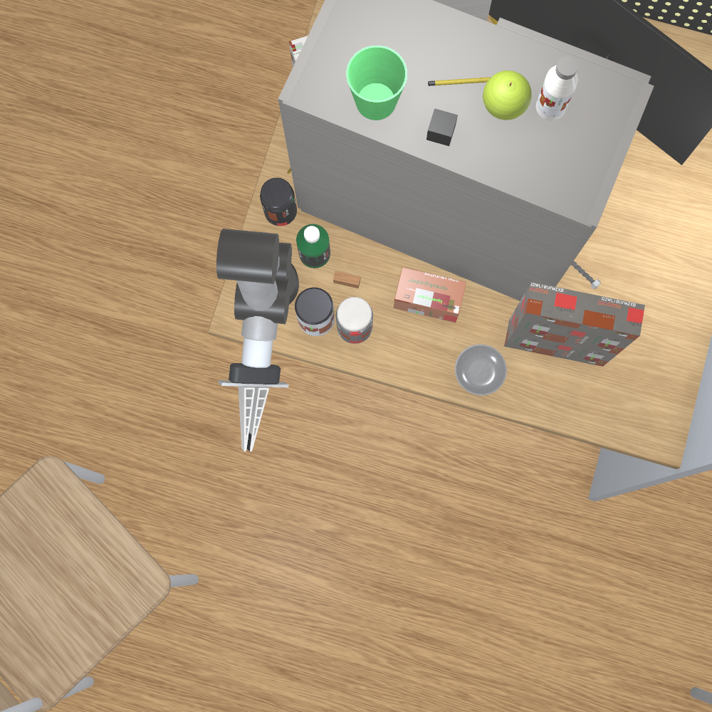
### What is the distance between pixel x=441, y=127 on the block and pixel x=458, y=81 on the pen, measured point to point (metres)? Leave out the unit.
0.1

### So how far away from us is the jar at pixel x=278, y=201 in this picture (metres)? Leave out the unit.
2.06

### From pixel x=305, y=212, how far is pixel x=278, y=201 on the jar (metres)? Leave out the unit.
0.12

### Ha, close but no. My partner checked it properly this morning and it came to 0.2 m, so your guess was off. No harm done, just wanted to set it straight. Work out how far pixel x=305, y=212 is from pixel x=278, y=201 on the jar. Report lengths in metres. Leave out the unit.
0.2

